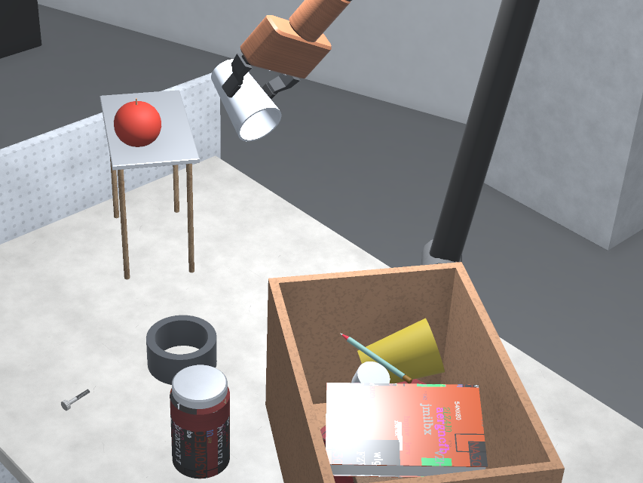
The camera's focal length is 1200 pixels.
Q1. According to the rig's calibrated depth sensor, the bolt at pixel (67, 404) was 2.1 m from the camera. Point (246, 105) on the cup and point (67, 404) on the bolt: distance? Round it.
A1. about 0.6 m

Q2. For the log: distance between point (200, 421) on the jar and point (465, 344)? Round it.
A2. about 0.5 m

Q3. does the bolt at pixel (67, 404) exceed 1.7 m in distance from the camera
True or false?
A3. true

